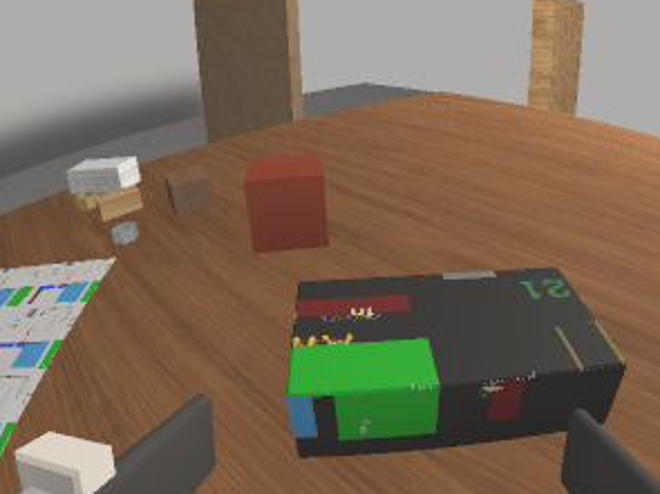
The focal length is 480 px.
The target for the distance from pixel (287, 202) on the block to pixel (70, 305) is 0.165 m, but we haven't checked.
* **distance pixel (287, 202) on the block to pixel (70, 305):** 0.136 m
